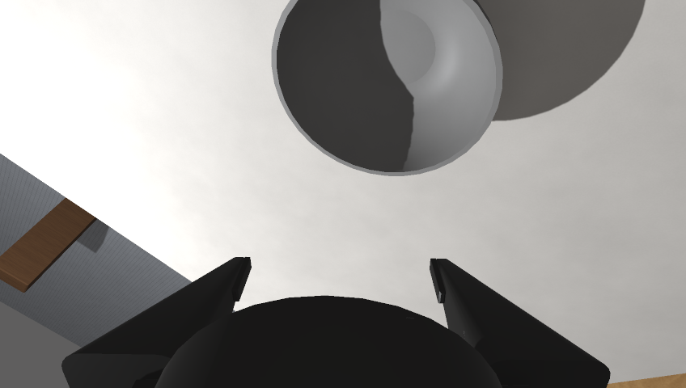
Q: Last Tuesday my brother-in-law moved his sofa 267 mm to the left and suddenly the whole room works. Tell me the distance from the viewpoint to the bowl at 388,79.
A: 270 mm
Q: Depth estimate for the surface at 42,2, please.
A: 311 mm
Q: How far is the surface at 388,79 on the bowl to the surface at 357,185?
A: 101 mm
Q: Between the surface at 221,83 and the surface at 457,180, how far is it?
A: 188 mm
